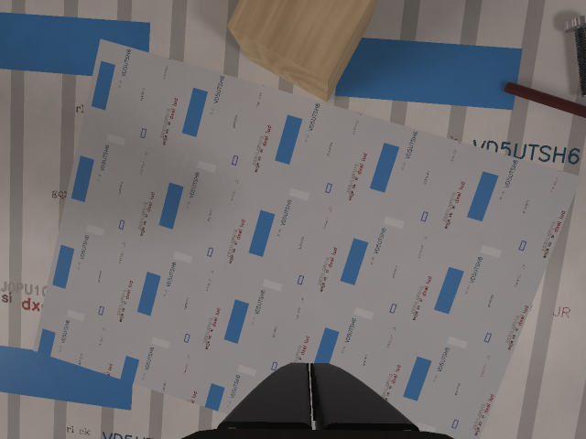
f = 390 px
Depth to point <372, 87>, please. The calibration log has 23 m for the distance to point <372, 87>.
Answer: 23 m can't be right. It looks like about 23cm.
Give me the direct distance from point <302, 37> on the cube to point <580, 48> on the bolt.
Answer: About 15.4cm
